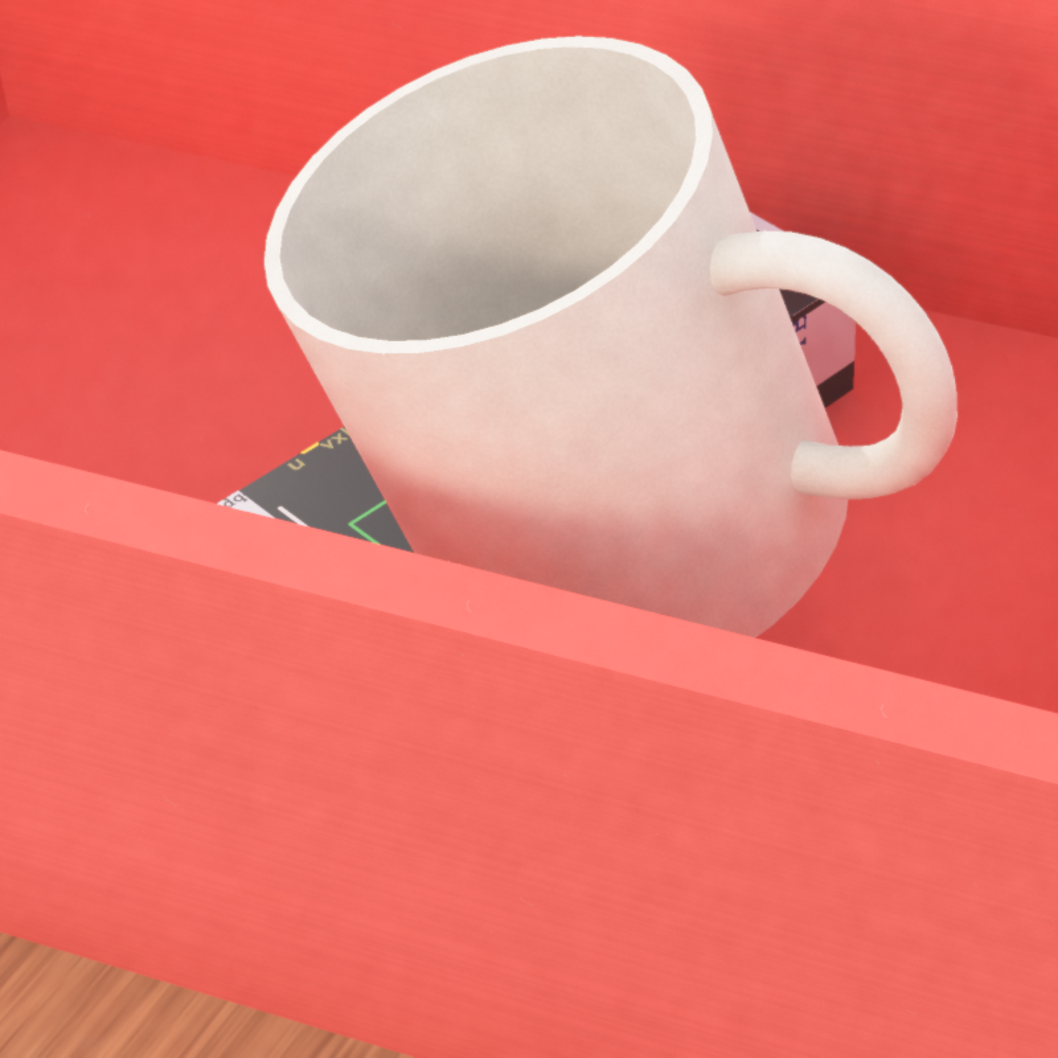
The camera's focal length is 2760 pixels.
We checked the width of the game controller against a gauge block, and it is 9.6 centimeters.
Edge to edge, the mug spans 12.3 centimeters.
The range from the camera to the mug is 47.6 centimeters.
